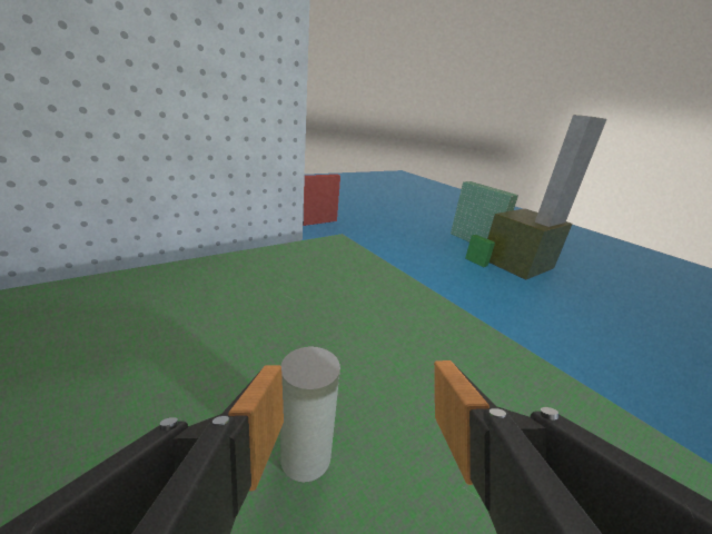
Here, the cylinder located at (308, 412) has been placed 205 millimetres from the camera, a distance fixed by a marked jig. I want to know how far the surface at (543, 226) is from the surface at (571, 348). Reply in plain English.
I get 1110 millimetres.

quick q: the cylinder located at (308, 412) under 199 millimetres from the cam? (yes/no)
no

